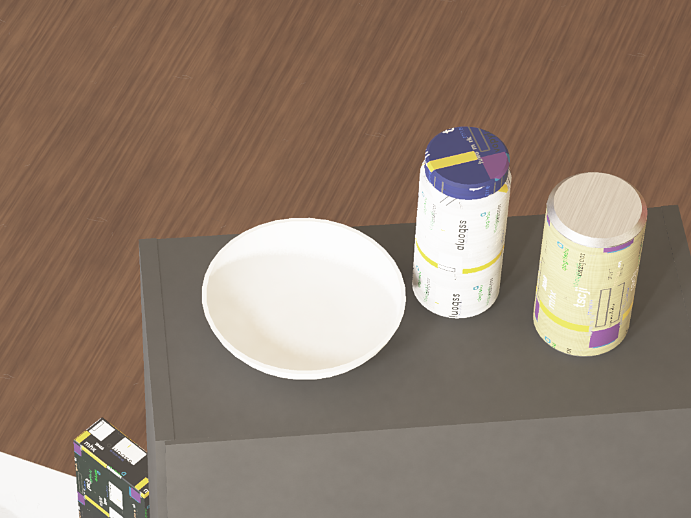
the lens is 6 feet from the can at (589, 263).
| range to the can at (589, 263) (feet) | 6 |
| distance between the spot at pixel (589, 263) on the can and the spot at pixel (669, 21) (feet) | 7 |
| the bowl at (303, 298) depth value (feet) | 6 |
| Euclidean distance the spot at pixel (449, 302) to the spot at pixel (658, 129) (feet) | 6 |
